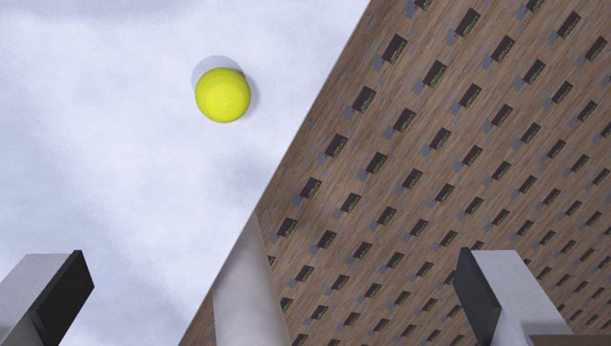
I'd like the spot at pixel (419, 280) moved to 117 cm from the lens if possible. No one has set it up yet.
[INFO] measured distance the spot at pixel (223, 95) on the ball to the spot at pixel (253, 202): 12.4 cm.
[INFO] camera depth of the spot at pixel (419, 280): 180.9 cm.
